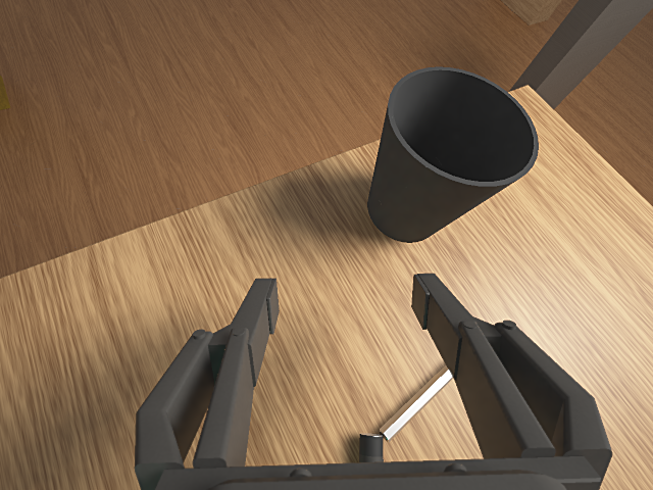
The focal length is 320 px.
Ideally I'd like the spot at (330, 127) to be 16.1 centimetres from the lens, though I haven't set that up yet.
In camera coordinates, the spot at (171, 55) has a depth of 158.3 centimetres.
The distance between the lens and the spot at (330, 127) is 152.9 centimetres.
